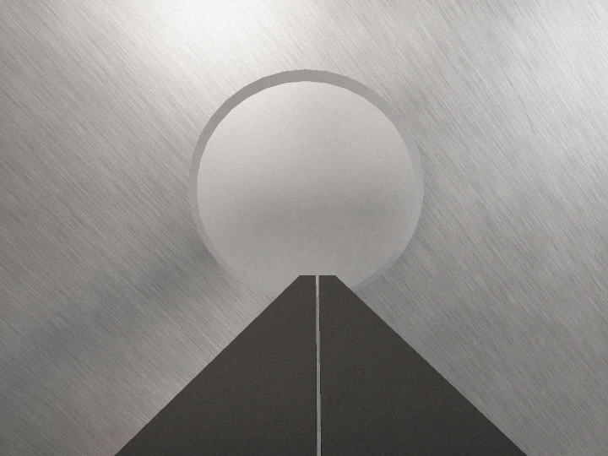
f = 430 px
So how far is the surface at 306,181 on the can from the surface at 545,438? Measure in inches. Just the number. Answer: 7.3
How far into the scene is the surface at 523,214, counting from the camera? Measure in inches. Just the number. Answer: 7.4
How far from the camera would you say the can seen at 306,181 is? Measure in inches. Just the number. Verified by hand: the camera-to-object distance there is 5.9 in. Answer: 5.9
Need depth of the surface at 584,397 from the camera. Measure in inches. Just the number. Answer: 8.3
